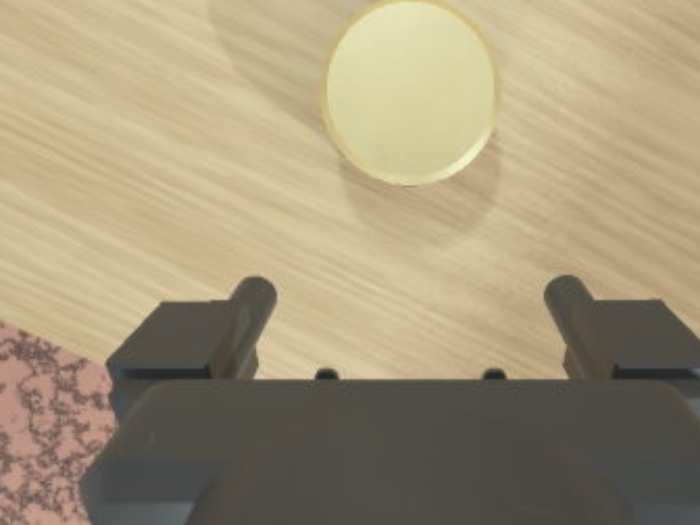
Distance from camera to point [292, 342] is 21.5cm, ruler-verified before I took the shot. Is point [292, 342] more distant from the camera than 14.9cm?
Yes.
